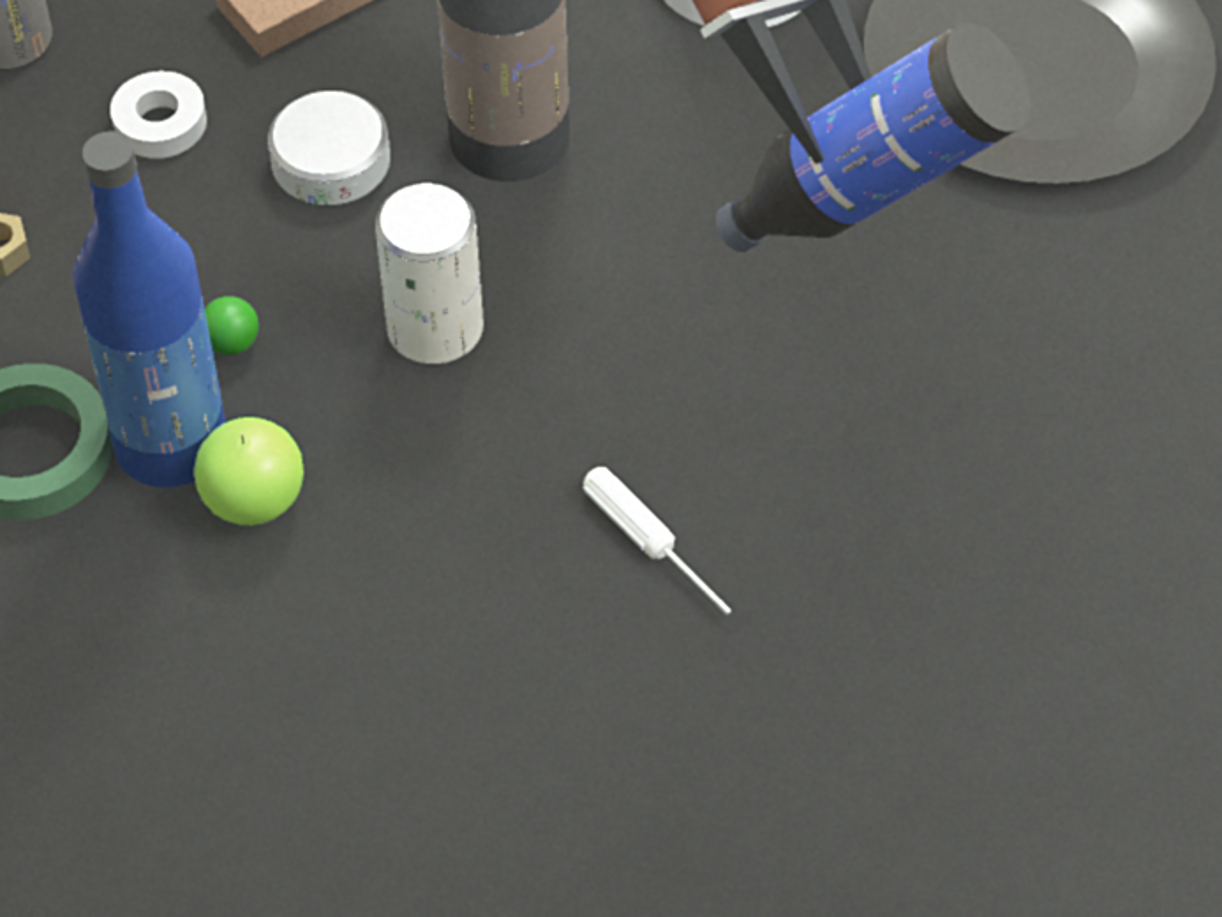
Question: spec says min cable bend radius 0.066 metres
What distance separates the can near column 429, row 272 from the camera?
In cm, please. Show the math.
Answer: True span: about 6.4 cm
Opposite edges: (381, 277), (478, 270)
Span in the image = sqrt((478 - 381)^2 + (277 - 270)^2) = 97 px
Focal length: about 3050 px
Depth = focal length * true span / span in the image = 3050 * 6.4 / 97 = 201.2 cm
